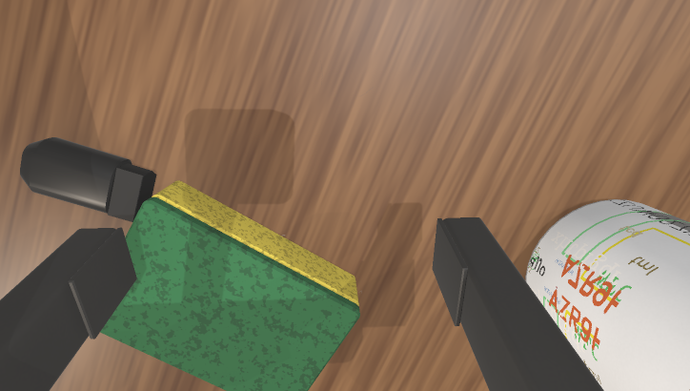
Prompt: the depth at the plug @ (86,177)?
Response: It's roughly 0.152 metres from the lens.

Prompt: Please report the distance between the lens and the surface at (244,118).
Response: Approximately 0.165 metres.

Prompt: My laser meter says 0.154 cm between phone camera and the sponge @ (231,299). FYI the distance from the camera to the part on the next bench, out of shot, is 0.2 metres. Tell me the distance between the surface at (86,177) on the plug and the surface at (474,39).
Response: Roughly 0.166 metres.

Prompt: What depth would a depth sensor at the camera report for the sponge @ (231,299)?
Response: 0.154 cm can't be right. It looks like about 0.154 metres.

